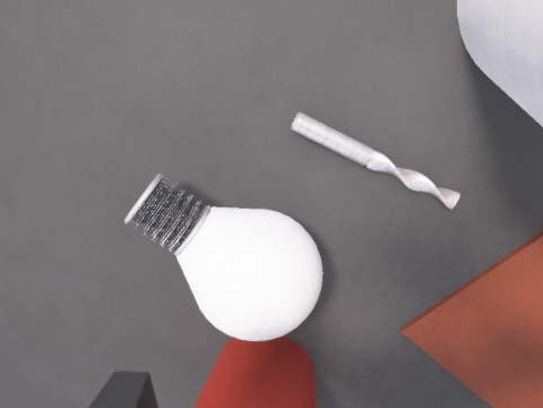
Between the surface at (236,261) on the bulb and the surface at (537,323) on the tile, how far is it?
around 16.4 centimetres

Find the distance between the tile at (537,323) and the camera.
around 23.8 centimetres

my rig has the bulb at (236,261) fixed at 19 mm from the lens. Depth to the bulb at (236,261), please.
19 mm can't be right. It looks like about 18.8 centimetres.

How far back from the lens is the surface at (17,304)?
around 28.2 centimetres

